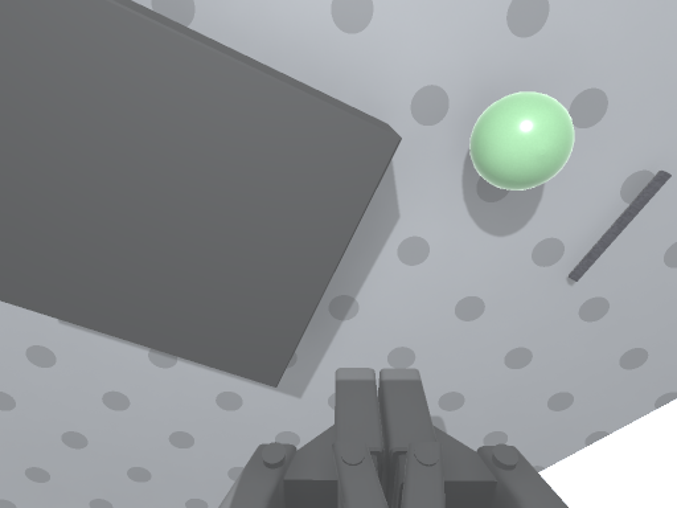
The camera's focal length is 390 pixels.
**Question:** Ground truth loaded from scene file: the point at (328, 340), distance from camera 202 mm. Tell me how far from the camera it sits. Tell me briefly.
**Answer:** Depth: 202 mm.

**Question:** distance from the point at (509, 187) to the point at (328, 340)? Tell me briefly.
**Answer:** 115 mm

